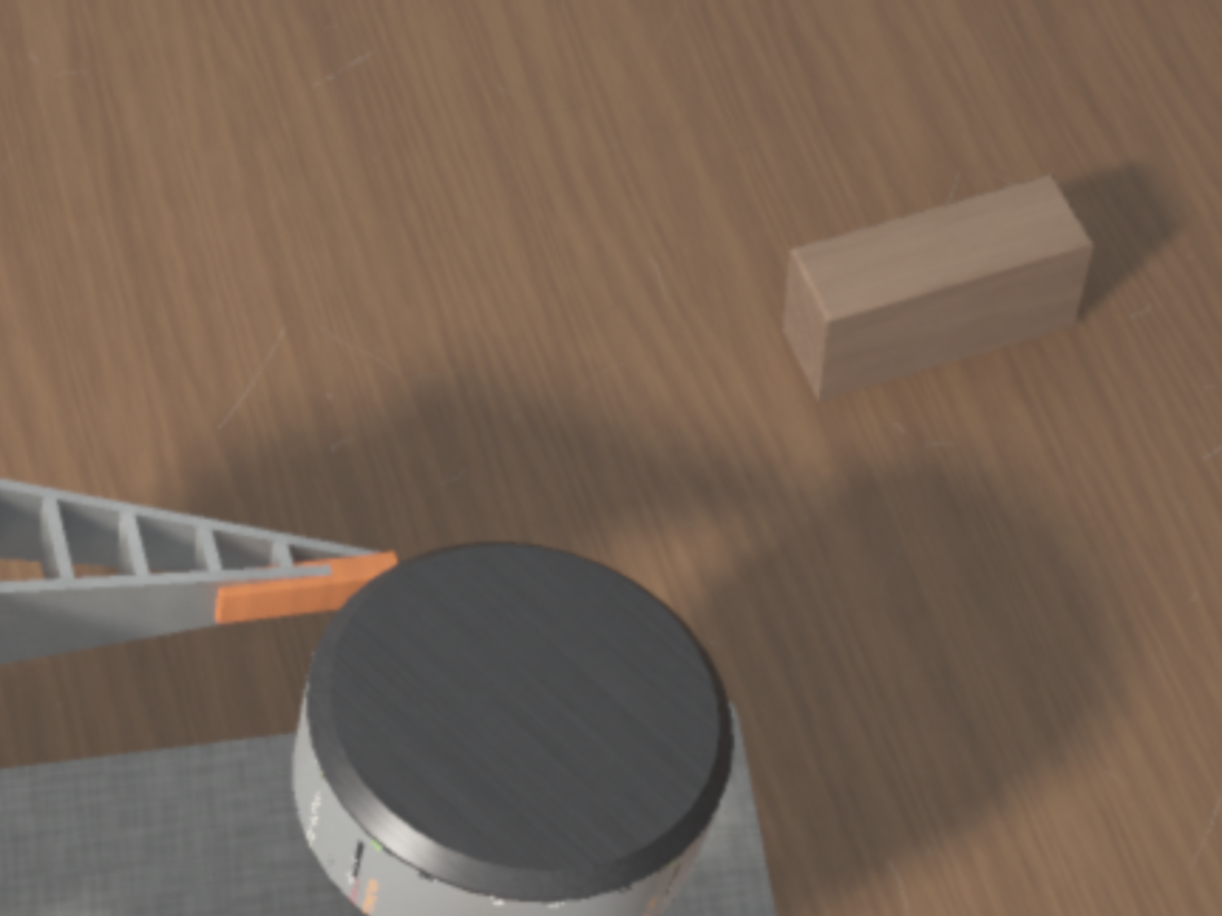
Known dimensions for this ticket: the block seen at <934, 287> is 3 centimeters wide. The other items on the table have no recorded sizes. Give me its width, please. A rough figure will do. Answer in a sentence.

The block seen at <934, 287> has a width of 3 centimeters.

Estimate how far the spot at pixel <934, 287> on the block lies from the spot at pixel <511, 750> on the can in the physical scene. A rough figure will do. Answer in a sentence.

The straight-line distance between the spot at pixel <511, 750> on the can and the spot at pixel <934, 287> on the block is 17 centimeters.

